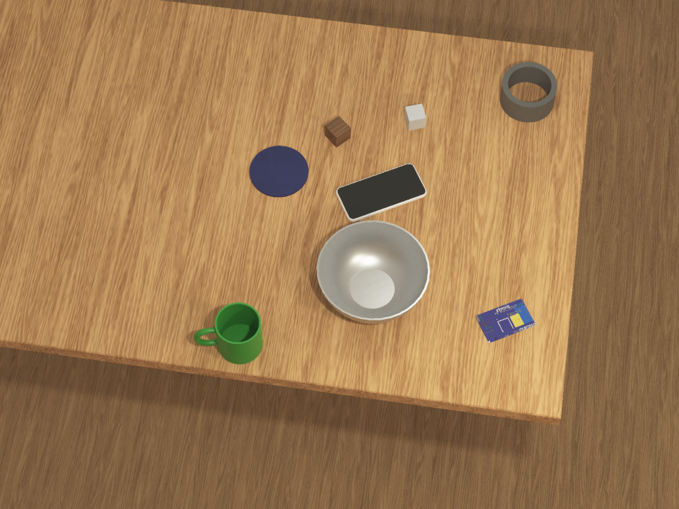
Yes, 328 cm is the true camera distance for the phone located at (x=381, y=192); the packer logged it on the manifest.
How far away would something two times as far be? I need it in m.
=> 6.56 metres
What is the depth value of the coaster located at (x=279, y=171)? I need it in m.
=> 3.31 metres
